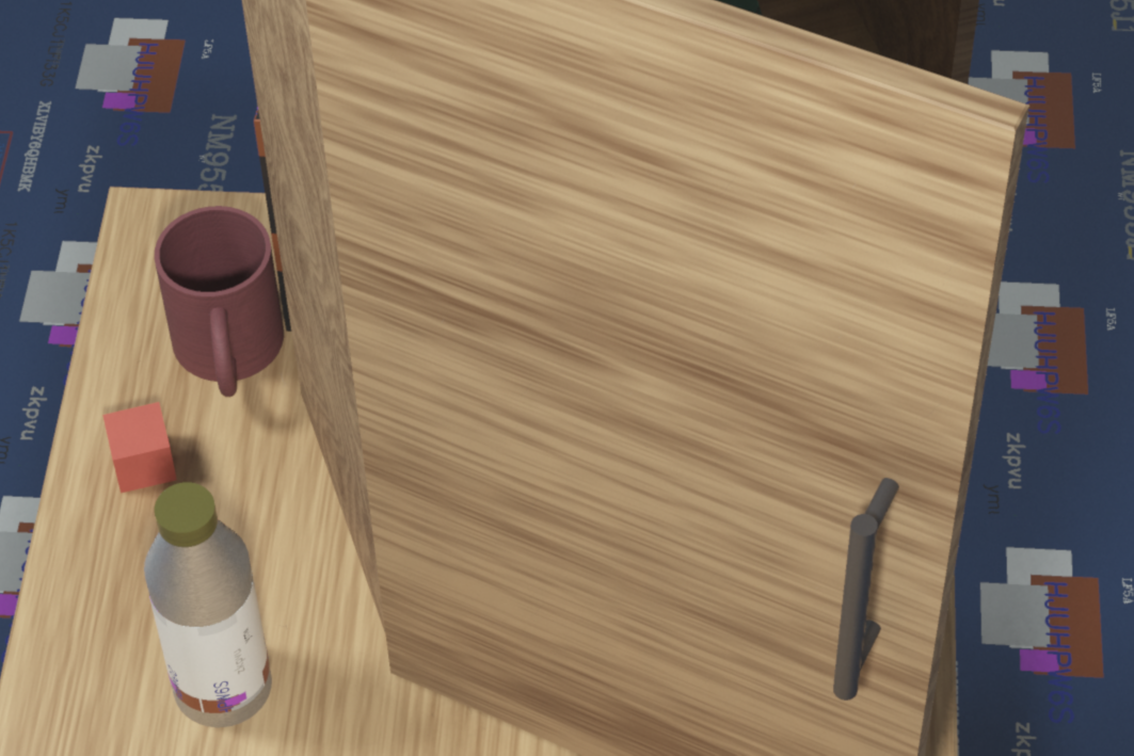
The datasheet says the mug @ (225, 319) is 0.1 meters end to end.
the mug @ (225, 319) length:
0.1 meters
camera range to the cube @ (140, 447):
1.6 meters
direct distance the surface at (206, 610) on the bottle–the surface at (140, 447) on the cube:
0.2 meters
